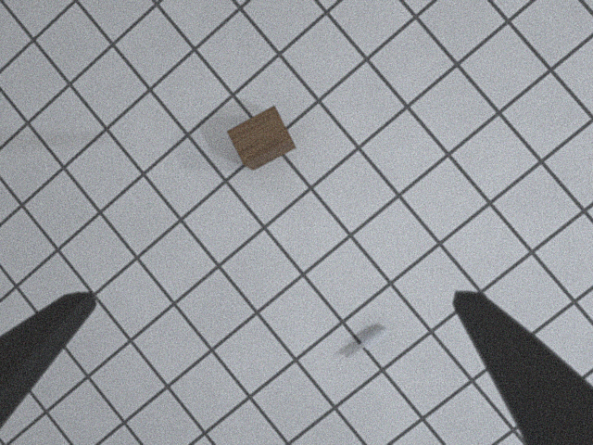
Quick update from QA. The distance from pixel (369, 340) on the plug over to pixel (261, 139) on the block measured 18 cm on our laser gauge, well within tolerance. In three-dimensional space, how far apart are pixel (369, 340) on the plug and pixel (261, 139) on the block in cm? 18 cm
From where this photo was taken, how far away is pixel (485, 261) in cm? 26.8 cm
